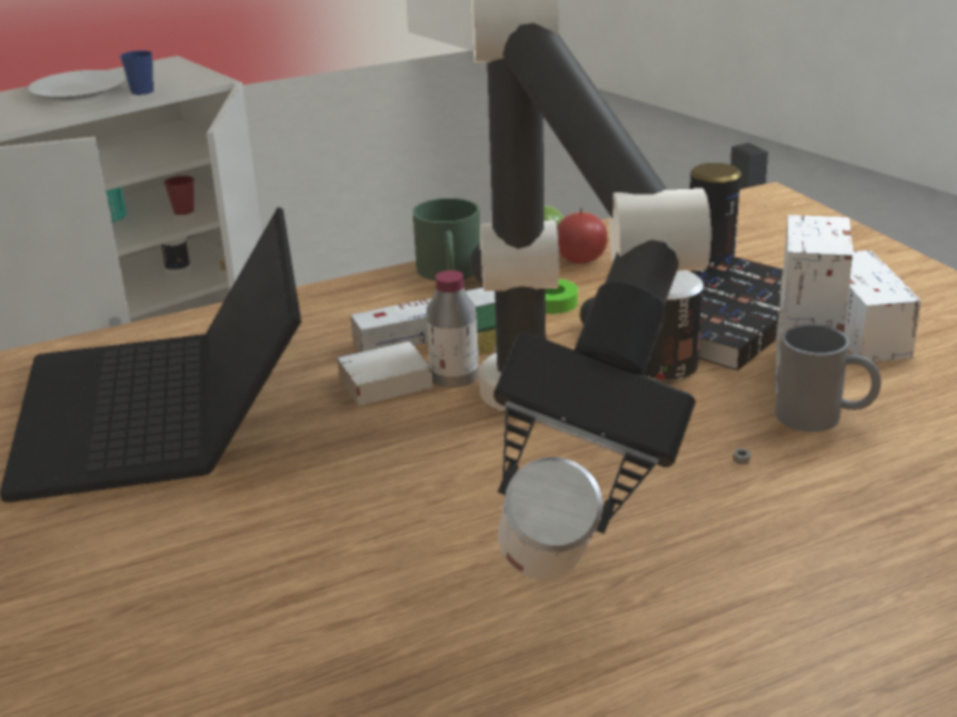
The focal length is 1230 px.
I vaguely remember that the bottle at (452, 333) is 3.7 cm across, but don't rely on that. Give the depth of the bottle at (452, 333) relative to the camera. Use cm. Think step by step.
True size ≈ 5.3 cm
Edges: (429, 330), (476, 327)
Size in the image = √((476 − 429)² + (330 − 327)²) = 47 px
Distance from the camera = focal length × true size / size in the image = 1230 × 5.3 / 47 = 138.7 cm
